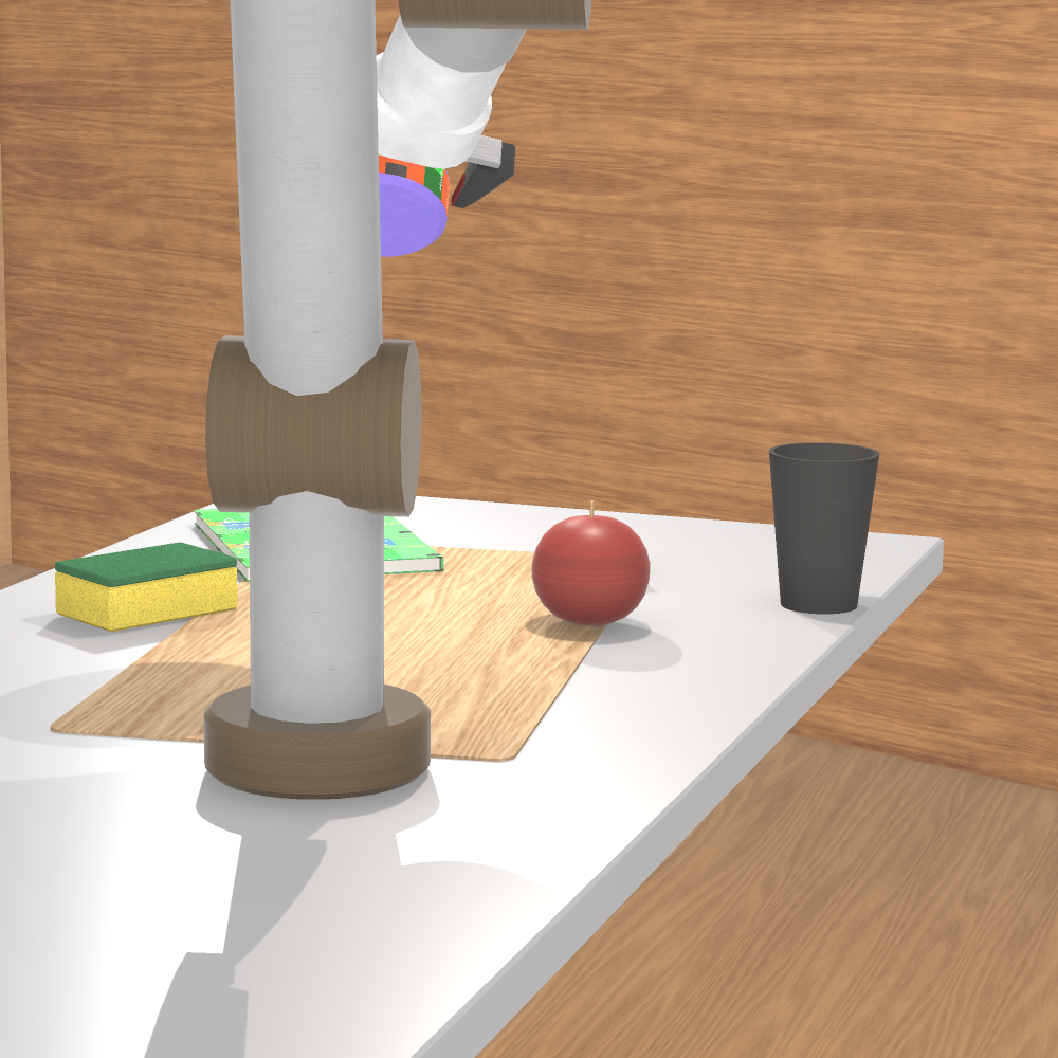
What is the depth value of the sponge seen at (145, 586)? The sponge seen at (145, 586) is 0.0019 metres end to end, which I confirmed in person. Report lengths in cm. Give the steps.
0.0019 metres can't be right, so I'll go by the picture.
True size: about 11.9 cm
Endpoints: (56, 600), (236, 572)
Apparent size = sqrt((236 - 56)^2 + (600 - 572)^2) = 182 px
Focal length: about 2760 px
Distance from the camera = focal length * true size / apparent size = 2760 * 11.9 / 182 = 180.5 cm
